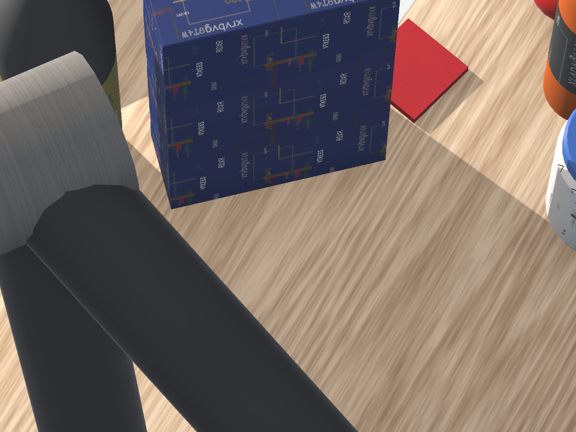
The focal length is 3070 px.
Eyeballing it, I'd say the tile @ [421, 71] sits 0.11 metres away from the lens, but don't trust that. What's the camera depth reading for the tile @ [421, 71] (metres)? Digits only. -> 2.09
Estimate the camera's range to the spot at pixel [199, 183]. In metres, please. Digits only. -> 2.02
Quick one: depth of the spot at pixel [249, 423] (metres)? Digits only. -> 1.38
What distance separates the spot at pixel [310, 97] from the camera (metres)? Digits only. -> 1.95
